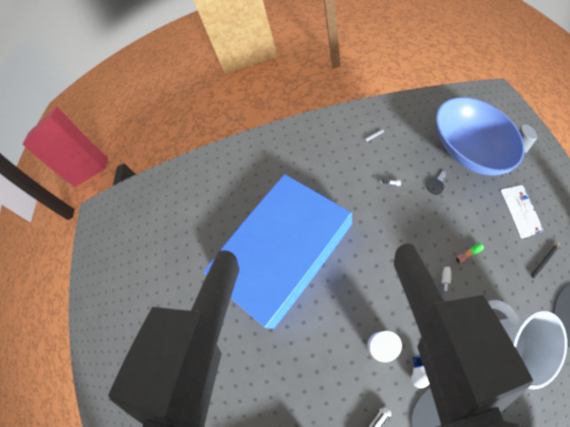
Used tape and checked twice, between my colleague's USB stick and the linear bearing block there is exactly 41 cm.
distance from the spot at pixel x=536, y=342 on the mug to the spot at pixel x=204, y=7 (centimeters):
209
